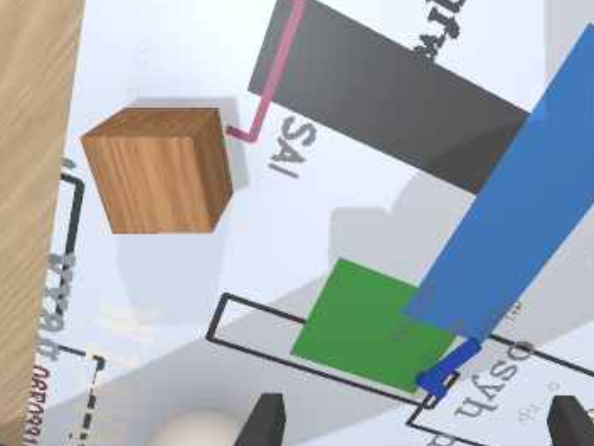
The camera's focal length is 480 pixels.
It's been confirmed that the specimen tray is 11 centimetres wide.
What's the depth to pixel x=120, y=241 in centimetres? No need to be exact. 20 centimetres
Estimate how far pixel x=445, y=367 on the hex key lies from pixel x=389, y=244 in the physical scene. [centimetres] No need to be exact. 7 centimetres
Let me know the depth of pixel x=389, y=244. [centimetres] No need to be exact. 19 centimetres
